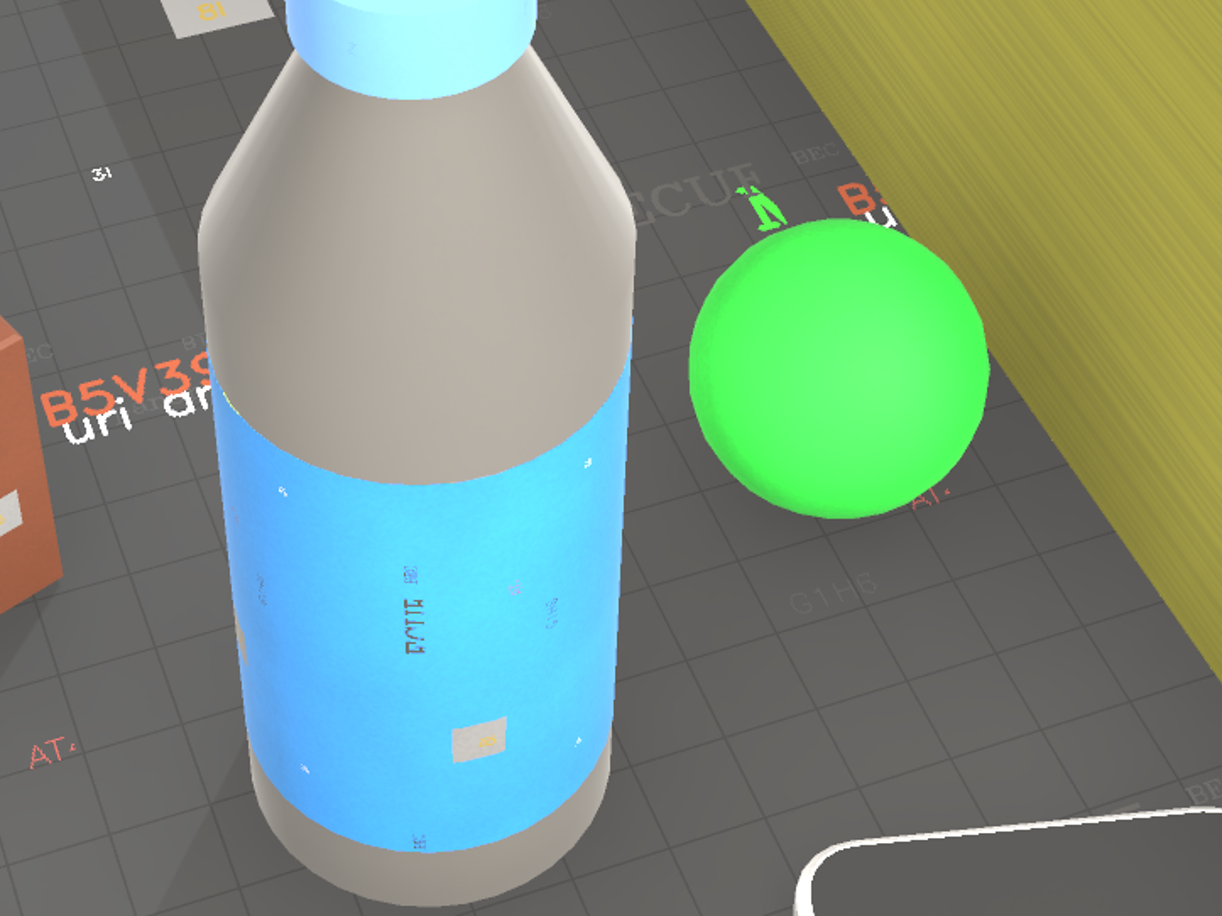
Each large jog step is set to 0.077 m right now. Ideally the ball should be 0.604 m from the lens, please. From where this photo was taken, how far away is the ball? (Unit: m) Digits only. 0.463
